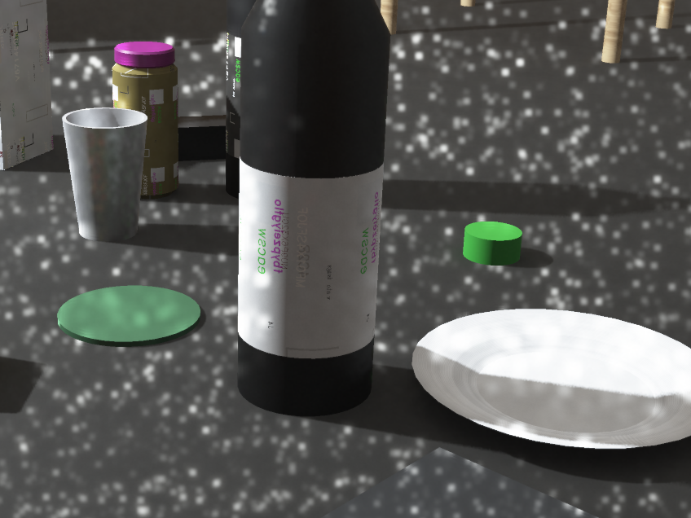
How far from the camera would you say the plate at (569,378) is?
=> Around 80.6cm
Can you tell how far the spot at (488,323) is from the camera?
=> Around 85.8cm
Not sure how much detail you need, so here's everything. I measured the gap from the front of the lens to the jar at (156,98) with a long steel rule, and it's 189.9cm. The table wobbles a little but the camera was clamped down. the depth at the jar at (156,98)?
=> 189.9cm
